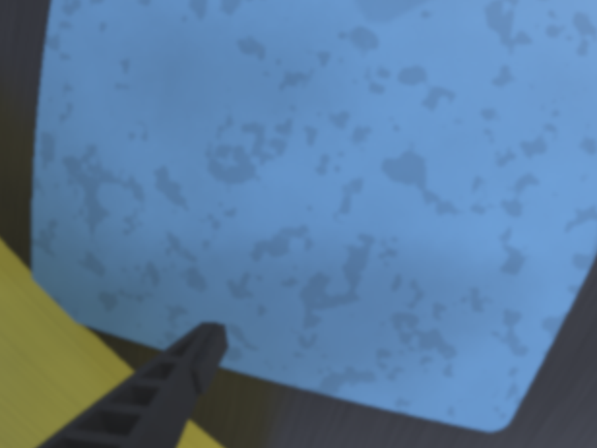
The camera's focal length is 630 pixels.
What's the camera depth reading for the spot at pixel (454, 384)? 0.237 m
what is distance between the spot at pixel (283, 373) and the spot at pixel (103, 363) 0.076 m
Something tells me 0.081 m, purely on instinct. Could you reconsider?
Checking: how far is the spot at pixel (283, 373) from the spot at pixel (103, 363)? 0.076 m
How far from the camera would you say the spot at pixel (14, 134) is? 0.223 m
